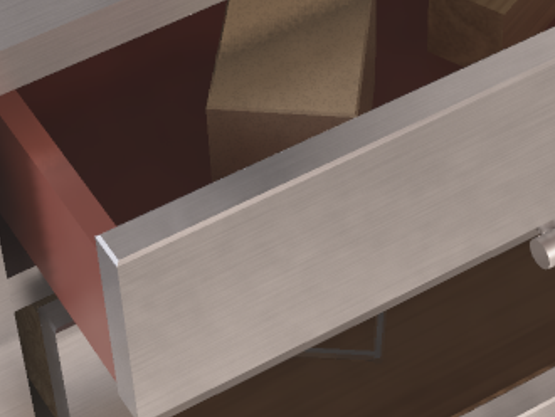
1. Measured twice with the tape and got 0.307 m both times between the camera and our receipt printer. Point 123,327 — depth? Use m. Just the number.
0.514
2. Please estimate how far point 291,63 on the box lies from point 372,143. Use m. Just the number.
0.057
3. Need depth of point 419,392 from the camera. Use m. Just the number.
0.761
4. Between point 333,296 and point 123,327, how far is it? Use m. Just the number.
0.069
